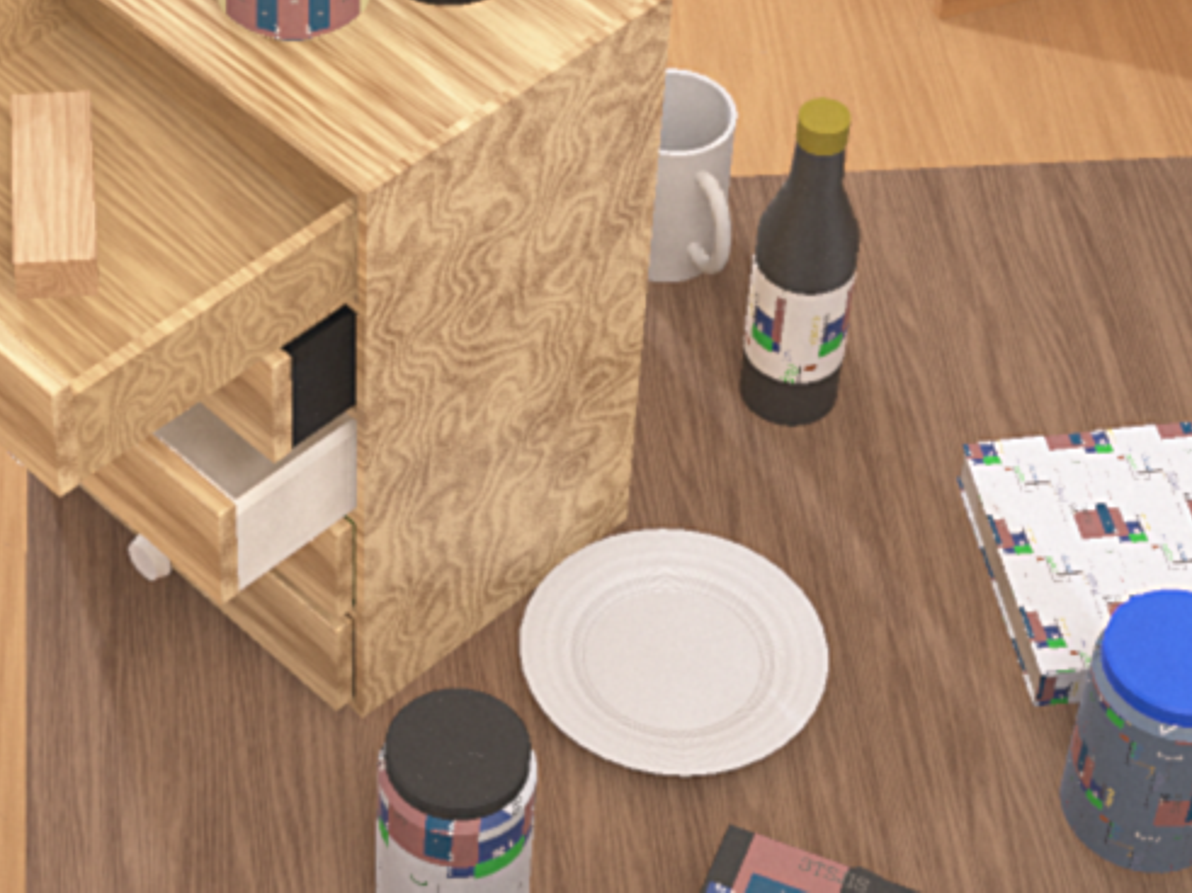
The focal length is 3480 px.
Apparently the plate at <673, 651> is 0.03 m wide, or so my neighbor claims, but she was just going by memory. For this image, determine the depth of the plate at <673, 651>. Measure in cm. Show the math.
True size ~ 17.3 cm
Opposite edges: (520, 651), (826, 651)
Size in pixels = 826 - 520 = 306 px
Depth = focal length * true size / size in pixels = 3480 * 17.3 / 306 = 196.7 cm
